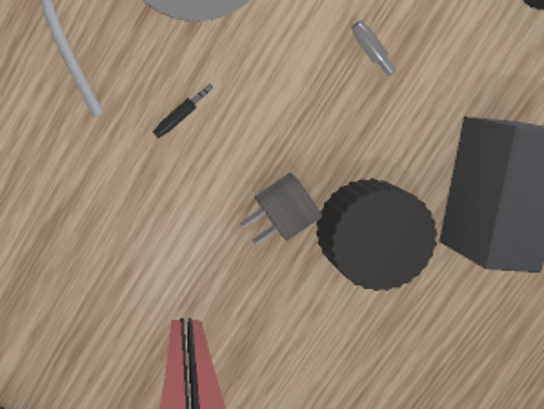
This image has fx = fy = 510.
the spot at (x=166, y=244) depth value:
29.5 centimetres
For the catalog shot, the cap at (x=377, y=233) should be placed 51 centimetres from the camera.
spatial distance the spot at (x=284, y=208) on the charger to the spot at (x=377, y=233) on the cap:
5.3 centimetres
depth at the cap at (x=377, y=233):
30.4 centimetres
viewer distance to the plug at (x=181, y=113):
26.8 centimetres
